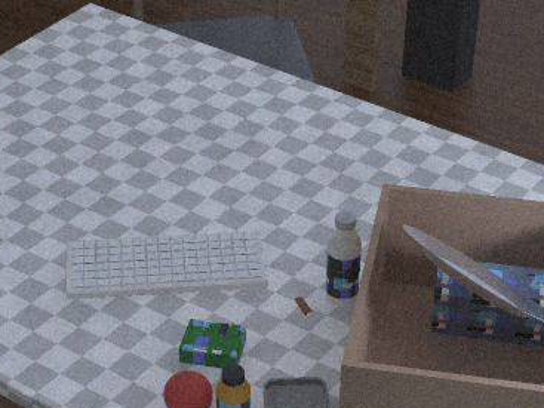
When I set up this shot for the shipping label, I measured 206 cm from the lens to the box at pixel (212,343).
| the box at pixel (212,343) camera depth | 206 cm |
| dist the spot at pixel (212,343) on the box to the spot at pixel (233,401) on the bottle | 17 cm |
